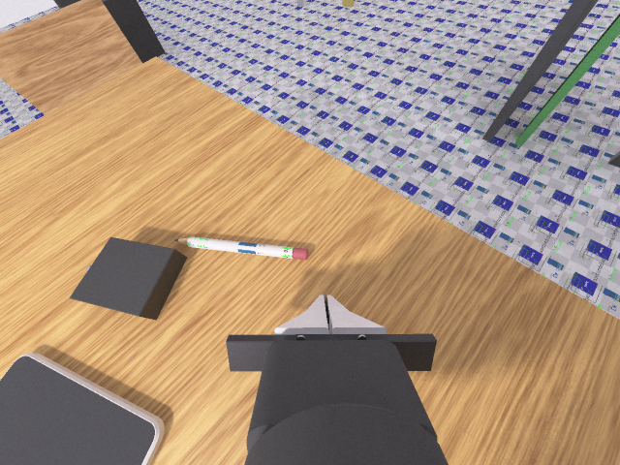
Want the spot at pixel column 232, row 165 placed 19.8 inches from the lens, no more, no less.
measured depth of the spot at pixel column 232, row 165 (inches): 10.9
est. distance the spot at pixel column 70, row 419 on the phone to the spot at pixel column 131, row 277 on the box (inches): 3.9
